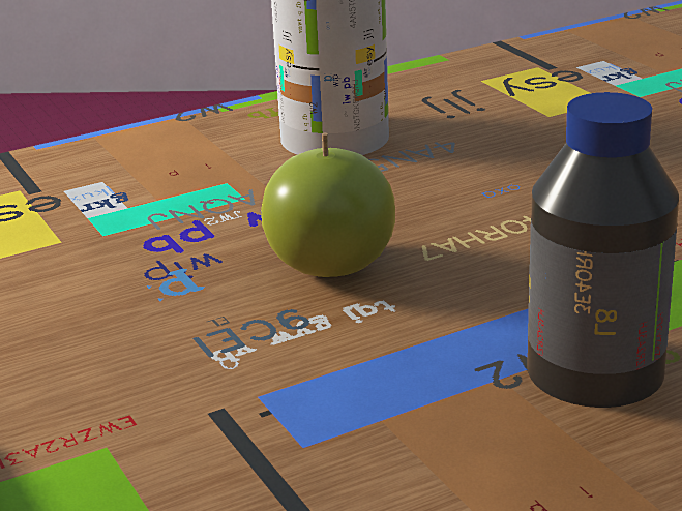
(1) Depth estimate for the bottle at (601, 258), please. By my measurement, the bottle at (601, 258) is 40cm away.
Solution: 40cm
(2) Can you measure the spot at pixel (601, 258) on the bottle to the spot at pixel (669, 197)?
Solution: around 2.8cm
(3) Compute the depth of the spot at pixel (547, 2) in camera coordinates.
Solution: around 239.6cm
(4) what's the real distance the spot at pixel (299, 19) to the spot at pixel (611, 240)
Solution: around 22.7cm
